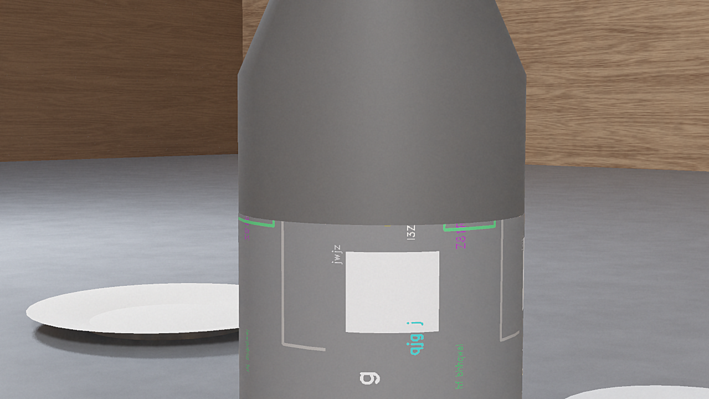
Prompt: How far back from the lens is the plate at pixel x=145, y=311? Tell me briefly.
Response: Roughly 93.4 cm from the viewpoint.

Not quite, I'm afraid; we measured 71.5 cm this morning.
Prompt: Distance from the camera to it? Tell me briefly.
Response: 71.5 cm.

